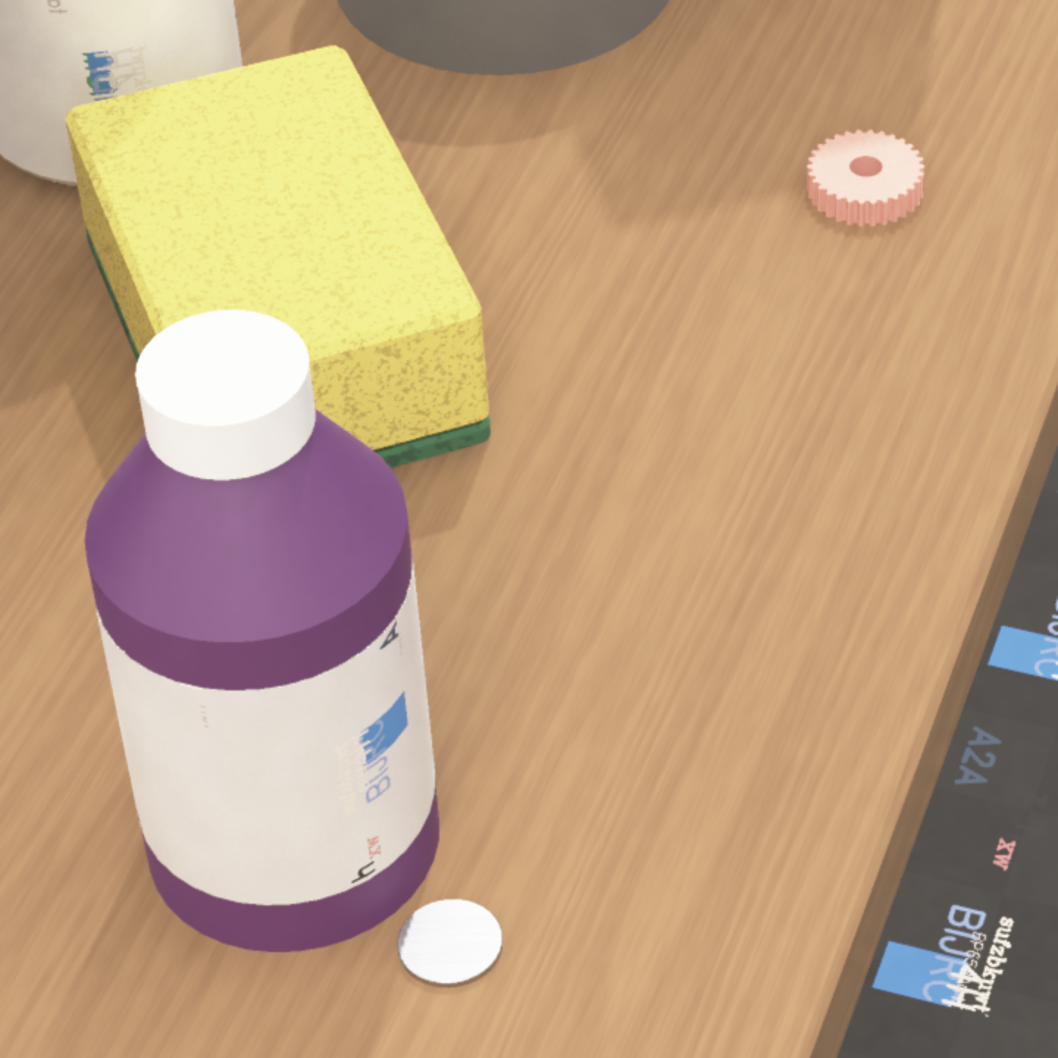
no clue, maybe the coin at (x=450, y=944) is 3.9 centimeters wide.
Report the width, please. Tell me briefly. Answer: My estimate is 2 centimeters.
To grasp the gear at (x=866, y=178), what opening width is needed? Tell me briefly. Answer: 2.8 centimeters or so.
